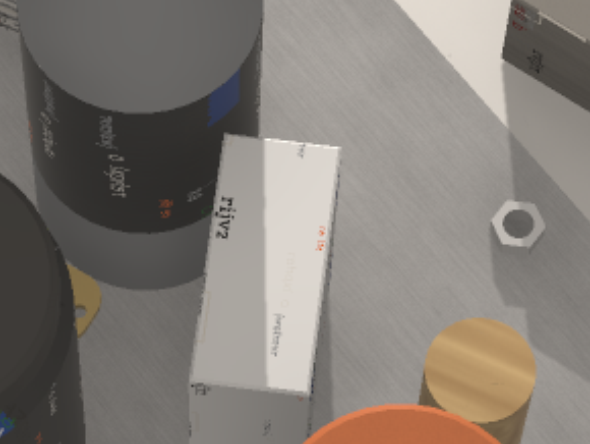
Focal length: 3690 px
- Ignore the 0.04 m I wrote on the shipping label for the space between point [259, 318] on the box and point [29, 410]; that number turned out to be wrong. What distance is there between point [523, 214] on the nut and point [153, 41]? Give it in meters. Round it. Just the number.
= 0.17
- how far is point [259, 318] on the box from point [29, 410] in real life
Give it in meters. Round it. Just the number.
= 0.06
